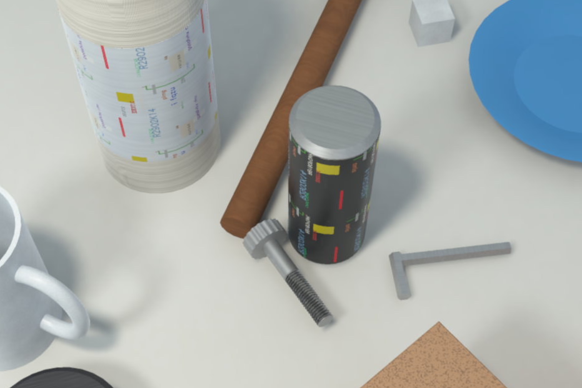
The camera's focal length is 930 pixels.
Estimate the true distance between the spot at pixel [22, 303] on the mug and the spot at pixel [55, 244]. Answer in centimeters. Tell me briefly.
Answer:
It's about 10.2 cm.
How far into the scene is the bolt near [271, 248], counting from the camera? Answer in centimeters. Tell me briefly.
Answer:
Looks like 61.8 cm.
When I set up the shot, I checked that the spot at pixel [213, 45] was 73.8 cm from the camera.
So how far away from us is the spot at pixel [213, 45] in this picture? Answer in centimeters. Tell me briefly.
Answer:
From what you told me, 73.8 cm.
